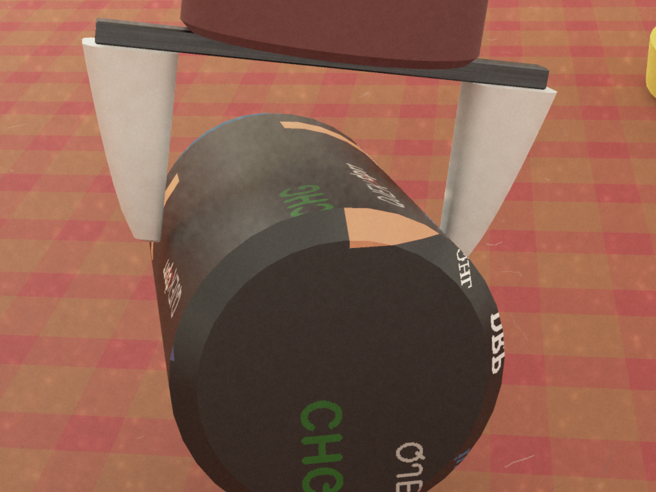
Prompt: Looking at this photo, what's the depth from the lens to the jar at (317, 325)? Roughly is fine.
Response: 27 cm

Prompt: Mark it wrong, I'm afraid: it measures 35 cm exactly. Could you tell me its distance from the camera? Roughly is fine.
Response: 35 cm

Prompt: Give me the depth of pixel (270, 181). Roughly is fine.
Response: 39 cm

